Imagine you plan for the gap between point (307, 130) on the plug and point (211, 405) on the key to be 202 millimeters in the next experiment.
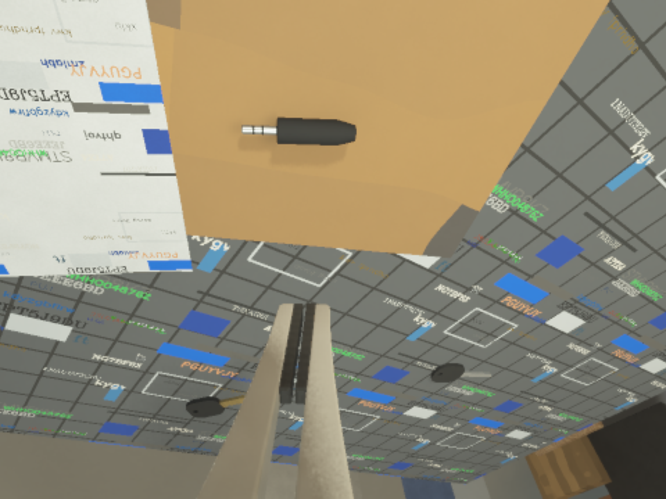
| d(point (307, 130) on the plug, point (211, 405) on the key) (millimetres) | 241 |
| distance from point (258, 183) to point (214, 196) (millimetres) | 21 |
